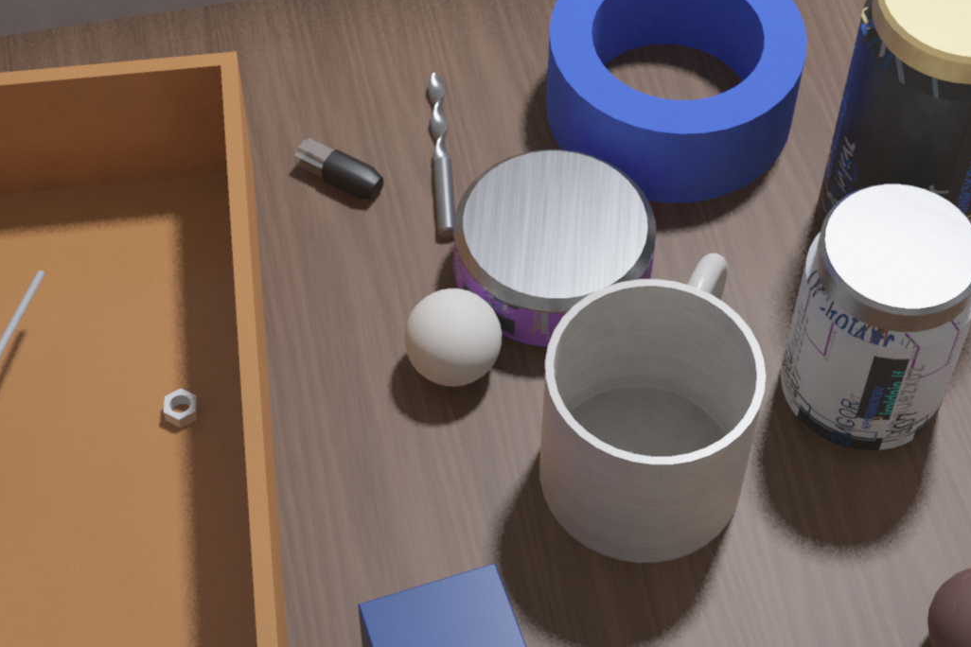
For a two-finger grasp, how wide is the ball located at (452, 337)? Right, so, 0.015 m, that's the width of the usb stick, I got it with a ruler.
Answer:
Roughly 0.039 m.
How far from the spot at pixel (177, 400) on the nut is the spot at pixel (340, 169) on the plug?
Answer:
Roughly 0.131 m.
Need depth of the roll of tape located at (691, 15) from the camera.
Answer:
Roughly 0.907 m.
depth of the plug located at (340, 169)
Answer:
Roughly 0.864 m.
